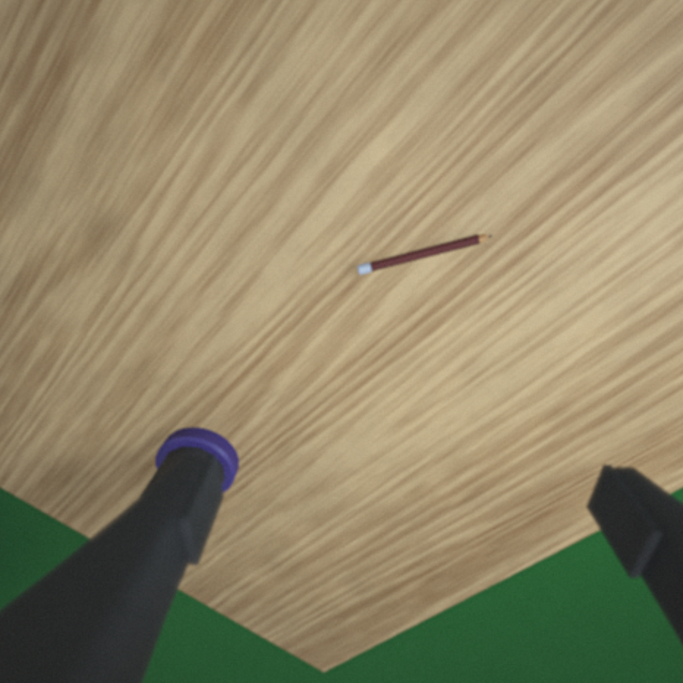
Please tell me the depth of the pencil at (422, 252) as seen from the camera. 13.6 inches
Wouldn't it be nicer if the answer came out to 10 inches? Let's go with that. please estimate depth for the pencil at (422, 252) 13.6 inches
